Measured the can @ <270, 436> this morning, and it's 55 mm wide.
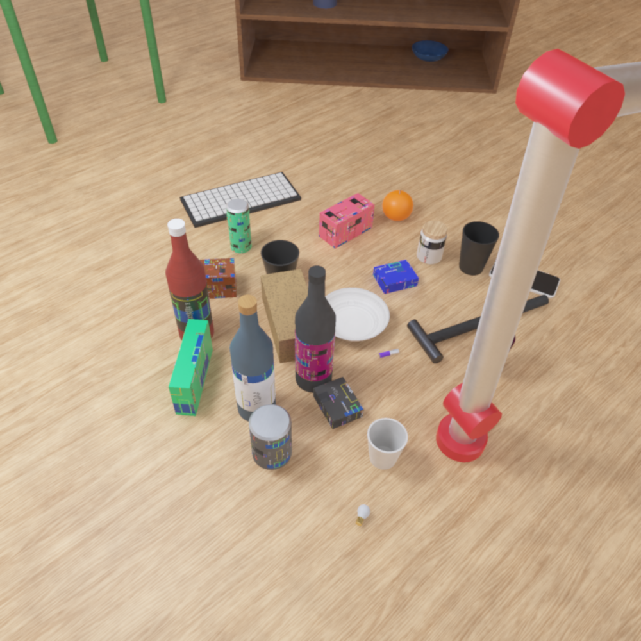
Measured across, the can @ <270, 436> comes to 55 mm.
